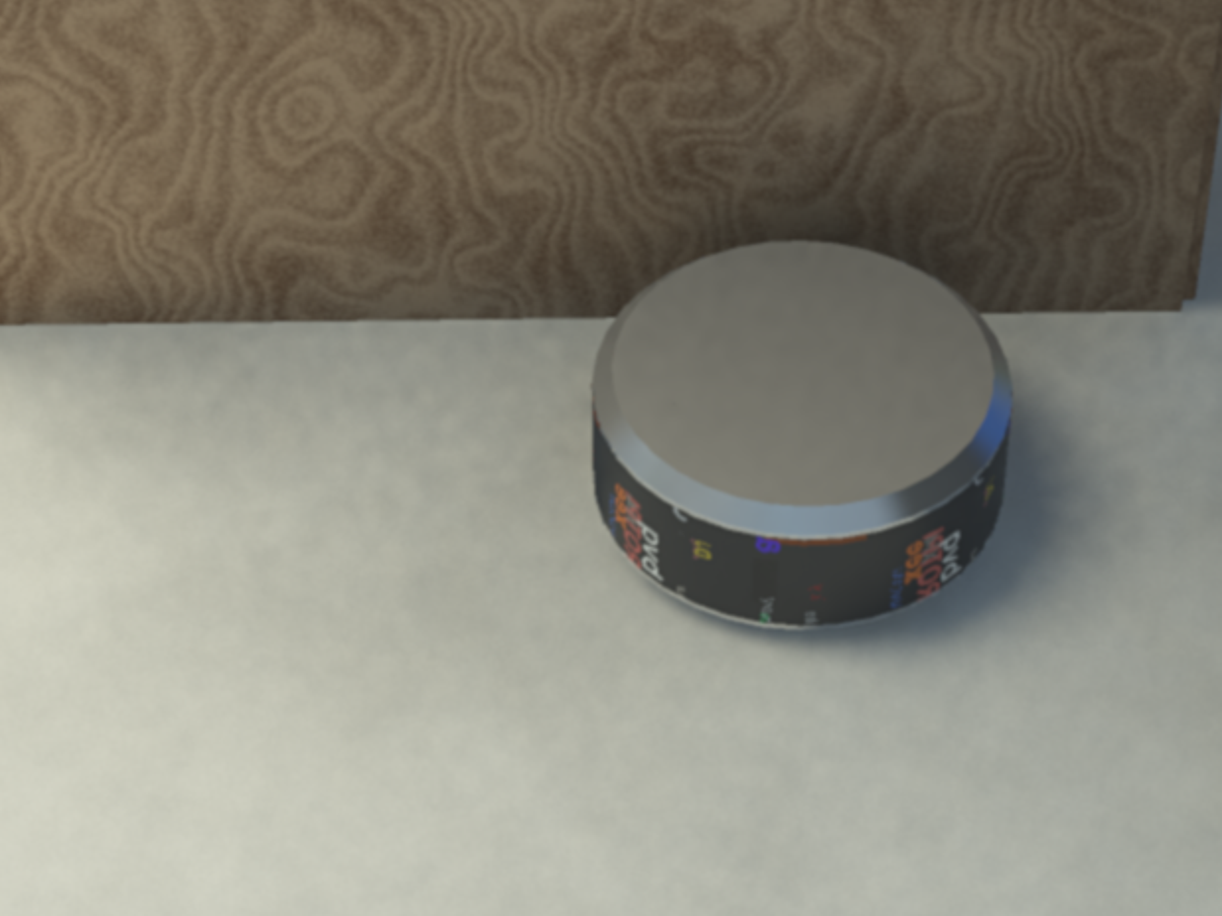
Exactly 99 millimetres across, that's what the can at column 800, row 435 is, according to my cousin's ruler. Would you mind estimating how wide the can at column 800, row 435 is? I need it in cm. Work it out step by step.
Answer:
Real span = 9.9 cm (given)
There's nothing to calculate: the width is 9.9 cm.
